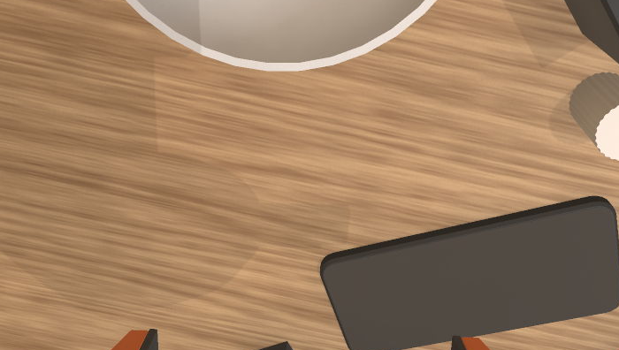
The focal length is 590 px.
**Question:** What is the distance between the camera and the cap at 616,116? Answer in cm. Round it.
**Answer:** About 22 cm.

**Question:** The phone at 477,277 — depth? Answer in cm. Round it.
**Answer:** About 29 cm.

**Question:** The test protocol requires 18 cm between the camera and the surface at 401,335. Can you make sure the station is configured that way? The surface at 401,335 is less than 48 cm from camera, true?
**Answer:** Yes.

